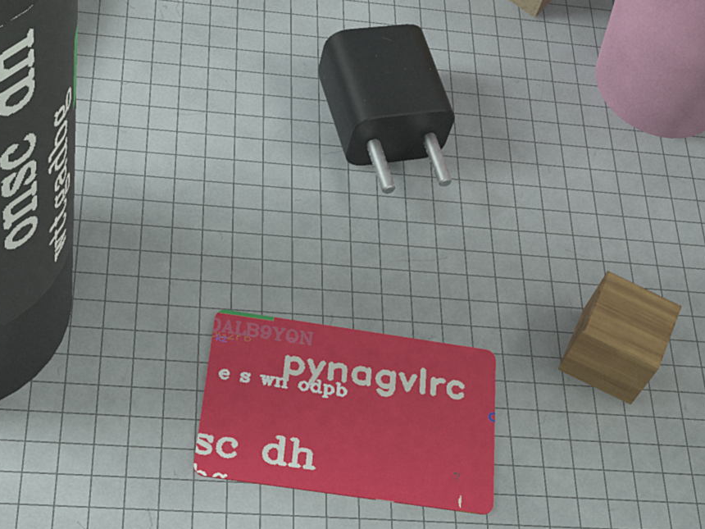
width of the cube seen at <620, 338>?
~0.026 meters
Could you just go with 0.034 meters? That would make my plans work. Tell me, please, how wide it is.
~0.026 meters
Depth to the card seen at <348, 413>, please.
~0.401 meters
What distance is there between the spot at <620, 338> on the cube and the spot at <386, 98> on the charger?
~0.104 meters
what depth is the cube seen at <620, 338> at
~0.404 meters
